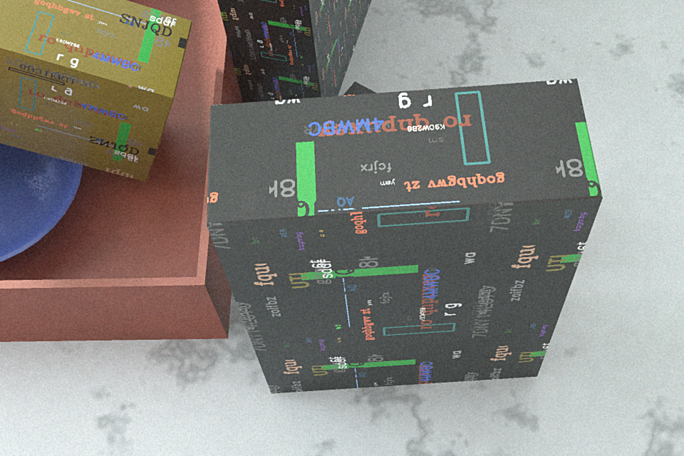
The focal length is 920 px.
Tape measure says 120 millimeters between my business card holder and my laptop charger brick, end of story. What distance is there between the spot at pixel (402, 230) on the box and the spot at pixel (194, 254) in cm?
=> 24 centimetres
